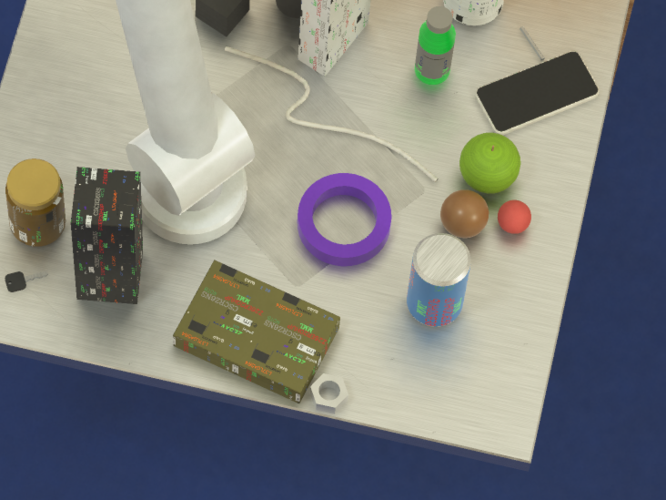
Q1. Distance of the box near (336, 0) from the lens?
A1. The box near (336, 0) sits 11.9 ft from the camera.

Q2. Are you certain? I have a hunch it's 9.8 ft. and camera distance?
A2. Along the camera's viewing axis, the box near (336, 0) is 11.9 ft out.

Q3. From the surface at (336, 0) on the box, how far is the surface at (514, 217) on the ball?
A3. The surface at (336, 0) on the box and the surface at (514, 217) on the ball are 1.1 ft apart.

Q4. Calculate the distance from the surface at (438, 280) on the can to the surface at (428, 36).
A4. The 3D distance between the surface at (438, 280) on the can and the surface at (428, 36) comes to 1.1 ft.

